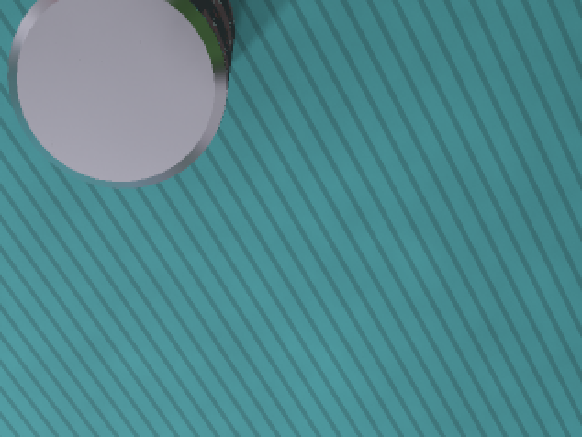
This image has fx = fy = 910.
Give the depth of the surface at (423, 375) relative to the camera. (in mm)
about 470 millimetres
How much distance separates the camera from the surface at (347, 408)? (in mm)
about 476 millimetres
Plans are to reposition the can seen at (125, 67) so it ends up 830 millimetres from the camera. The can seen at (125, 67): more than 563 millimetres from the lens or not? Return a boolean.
false
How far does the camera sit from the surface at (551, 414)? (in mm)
about 481 millimetres
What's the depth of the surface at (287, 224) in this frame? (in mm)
about 436 millimetres
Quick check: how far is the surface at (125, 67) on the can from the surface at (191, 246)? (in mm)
about 157 millimetres
